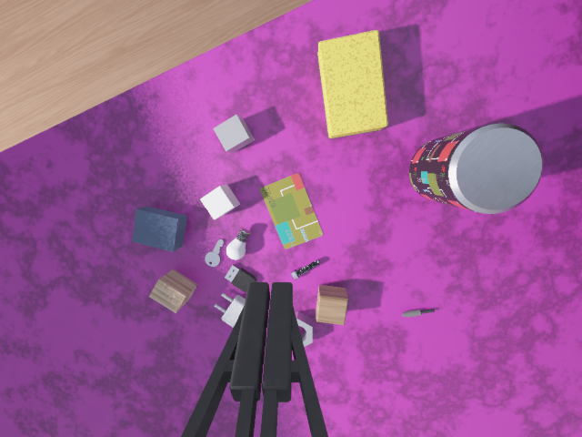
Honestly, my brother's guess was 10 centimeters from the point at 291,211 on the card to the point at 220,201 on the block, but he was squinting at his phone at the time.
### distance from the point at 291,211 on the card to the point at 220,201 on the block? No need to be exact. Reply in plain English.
9 centimeters or so.

